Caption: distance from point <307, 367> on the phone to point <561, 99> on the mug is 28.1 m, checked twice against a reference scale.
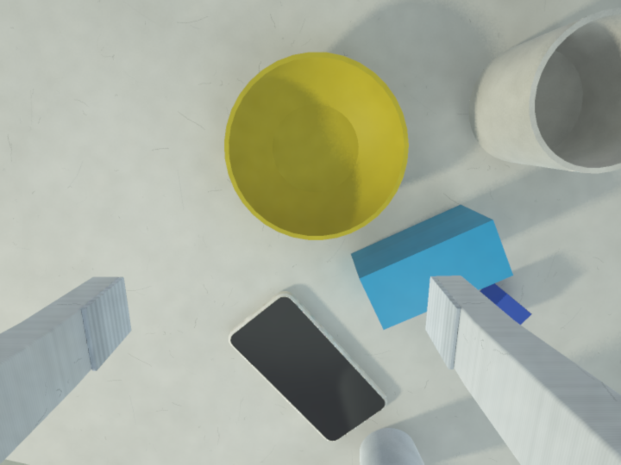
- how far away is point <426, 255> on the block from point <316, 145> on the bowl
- Approx. 11 cm
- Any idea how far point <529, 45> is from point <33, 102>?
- Approx. 33.3 cm
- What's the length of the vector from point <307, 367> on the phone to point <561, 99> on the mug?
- It looks closer to 28.1 cm, so I'd double-check that 28.1 m.
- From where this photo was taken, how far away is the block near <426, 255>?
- Approx. 24.7 cm
